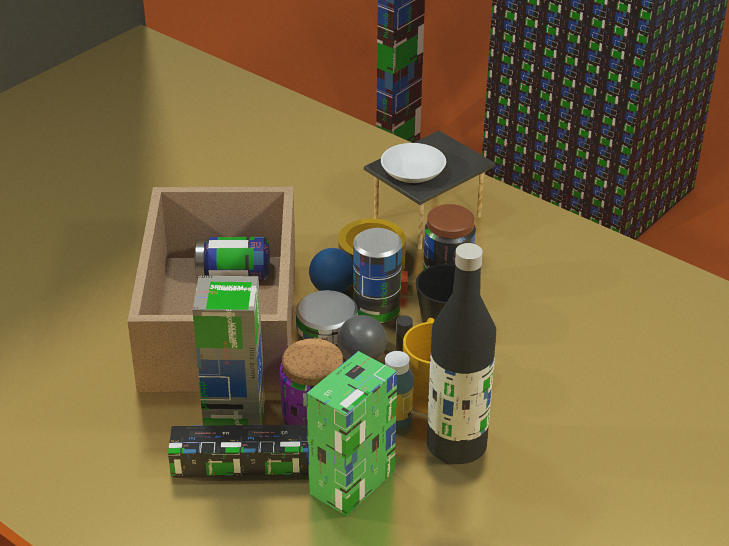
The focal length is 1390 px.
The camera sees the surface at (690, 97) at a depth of 3.29 m.
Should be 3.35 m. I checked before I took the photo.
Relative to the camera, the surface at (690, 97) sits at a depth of 3.35 m.
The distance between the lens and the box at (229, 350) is 1.7 m.
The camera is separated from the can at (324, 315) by 1.93 m.
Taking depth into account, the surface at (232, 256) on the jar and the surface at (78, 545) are 0.52 m apart.
